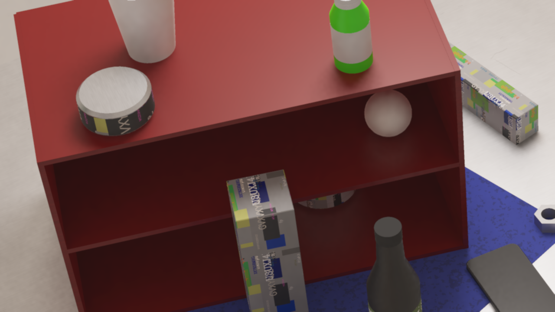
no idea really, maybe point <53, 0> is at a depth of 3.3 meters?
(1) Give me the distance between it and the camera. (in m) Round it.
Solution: Looks like 4 meters.
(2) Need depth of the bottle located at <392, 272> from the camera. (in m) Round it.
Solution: 2 meters, roughly.
